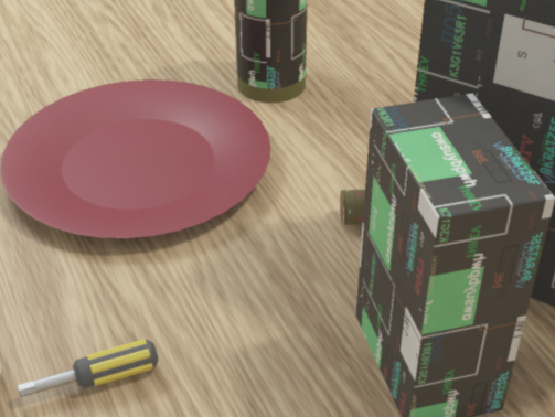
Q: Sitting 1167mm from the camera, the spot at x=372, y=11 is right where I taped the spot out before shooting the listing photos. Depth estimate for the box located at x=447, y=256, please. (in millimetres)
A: Around 558mm.
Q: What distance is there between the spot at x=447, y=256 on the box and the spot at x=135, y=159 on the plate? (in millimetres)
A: Around 442mm.
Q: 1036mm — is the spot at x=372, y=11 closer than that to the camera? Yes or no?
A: No.
